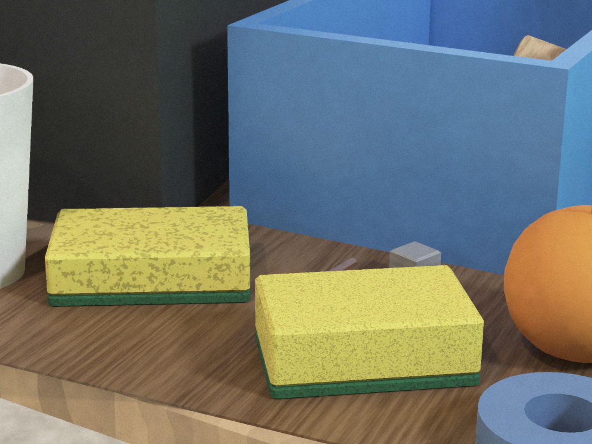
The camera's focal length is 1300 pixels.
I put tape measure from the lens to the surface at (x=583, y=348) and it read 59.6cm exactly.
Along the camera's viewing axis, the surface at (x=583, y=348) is 59.6cm out.
